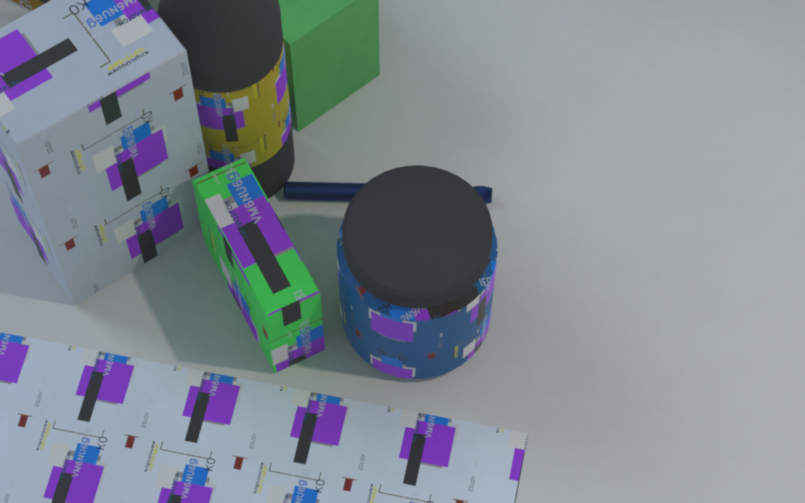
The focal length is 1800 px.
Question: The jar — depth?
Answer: 85 centimeters

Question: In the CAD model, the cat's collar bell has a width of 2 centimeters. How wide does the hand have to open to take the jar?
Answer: 8 centimeters

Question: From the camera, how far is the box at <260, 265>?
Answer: 88 centimeters

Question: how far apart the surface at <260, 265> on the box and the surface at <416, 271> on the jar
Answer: 8 centimeters

